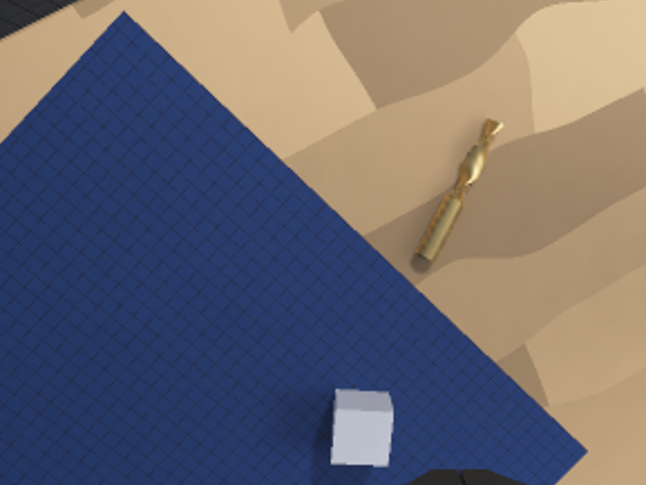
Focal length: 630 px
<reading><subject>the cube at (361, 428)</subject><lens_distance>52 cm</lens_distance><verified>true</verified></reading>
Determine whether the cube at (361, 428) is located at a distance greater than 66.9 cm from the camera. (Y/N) N
